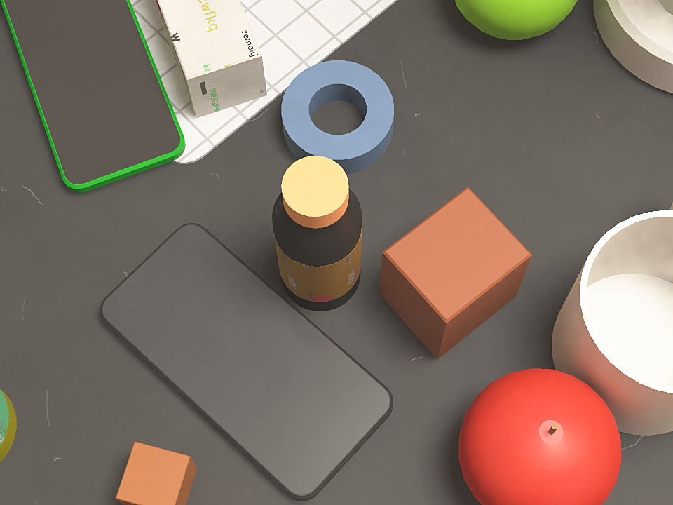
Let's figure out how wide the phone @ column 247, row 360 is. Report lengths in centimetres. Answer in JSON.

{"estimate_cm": 7}

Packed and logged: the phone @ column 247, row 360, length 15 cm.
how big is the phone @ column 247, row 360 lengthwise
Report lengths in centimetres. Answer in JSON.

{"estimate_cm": 15}

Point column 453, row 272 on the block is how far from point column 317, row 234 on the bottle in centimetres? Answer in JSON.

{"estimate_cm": 7}

